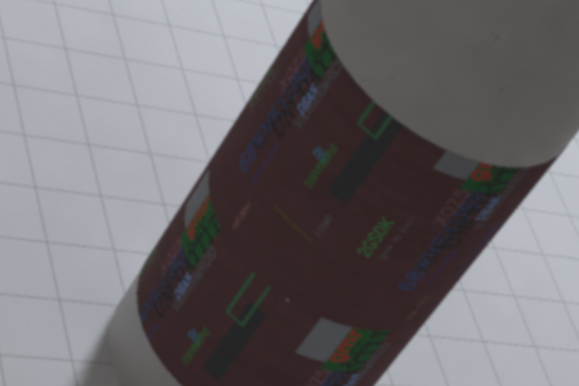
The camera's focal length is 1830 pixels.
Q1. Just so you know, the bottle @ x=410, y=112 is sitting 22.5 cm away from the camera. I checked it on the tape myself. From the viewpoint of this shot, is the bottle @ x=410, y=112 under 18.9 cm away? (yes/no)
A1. no

